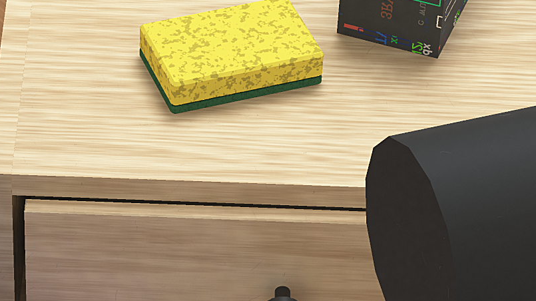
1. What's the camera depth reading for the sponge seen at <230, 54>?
~1.59 meters
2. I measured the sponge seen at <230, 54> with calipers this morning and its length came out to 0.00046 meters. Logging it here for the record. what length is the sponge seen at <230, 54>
I think there's been a mix-up: it looks like 0.11 meters, not 0.00046 meters.
